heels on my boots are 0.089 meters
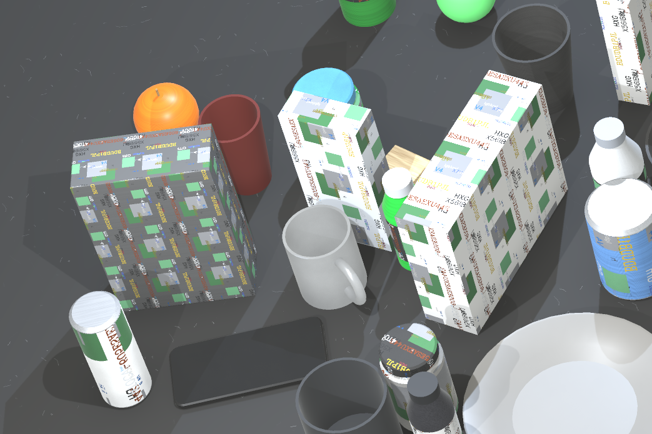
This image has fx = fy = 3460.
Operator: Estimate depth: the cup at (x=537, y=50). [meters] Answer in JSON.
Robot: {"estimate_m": 3.64}
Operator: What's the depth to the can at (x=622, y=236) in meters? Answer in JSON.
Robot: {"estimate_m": 3.37}
